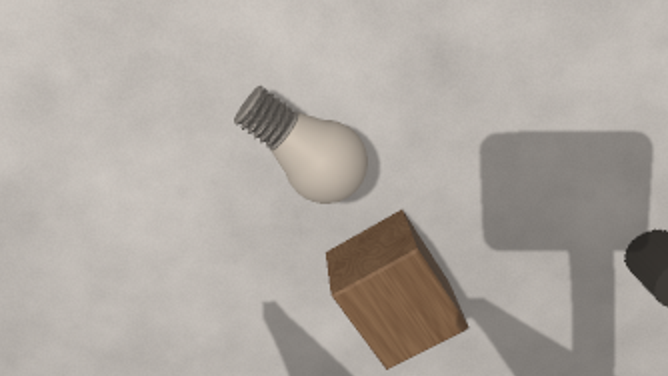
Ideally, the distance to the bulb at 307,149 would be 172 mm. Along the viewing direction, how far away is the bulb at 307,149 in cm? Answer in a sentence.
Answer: The z-distance from the camera to the bulb at 307,149 is 22.6 cm.
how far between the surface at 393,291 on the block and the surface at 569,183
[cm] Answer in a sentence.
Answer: As the crow flies, the surface at 393,291 on the block to the surface at 569,183 is 8.6 cm.
